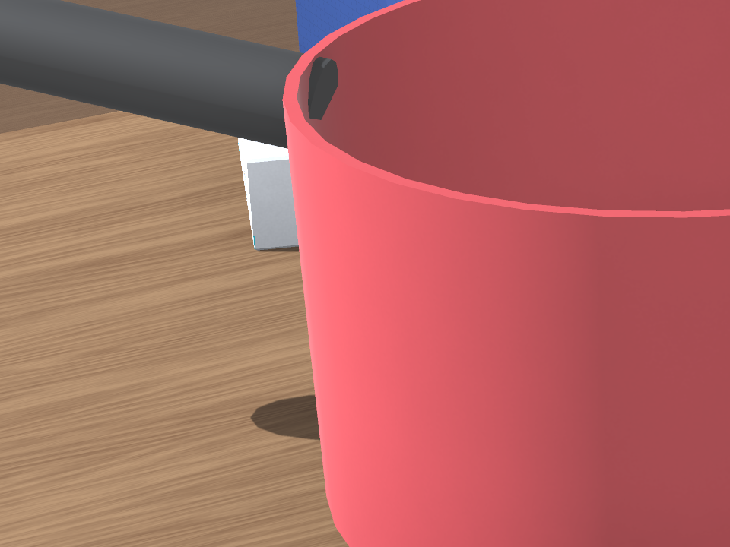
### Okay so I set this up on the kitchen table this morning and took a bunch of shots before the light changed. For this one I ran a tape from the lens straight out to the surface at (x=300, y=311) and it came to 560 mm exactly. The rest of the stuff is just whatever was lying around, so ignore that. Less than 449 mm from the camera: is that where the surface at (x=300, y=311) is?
No.

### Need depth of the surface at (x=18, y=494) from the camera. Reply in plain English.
The z-distance from the camera to the surface at (x=18, y=494) is 485 mm.

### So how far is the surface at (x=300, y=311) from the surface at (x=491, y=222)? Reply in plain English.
The 3D distance between the surface at (x=300, y=311) and the surface at (x=491, y=222) comes to 173 mm.

